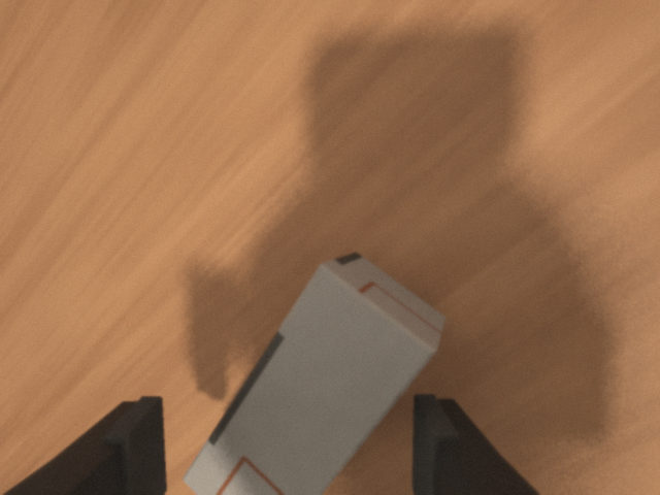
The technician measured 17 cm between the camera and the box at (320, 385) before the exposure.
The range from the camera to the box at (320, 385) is 17 cm.
